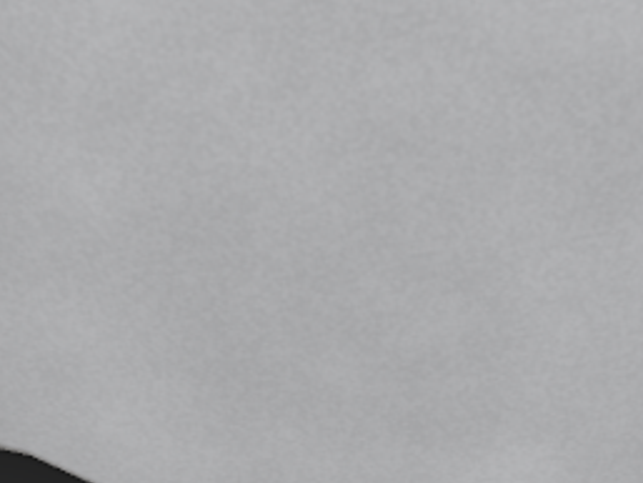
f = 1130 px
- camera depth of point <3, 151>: 0.11 m
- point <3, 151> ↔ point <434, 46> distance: 0.04 m
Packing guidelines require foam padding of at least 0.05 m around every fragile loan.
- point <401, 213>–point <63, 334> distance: 0.04 m
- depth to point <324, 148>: 0.11 m
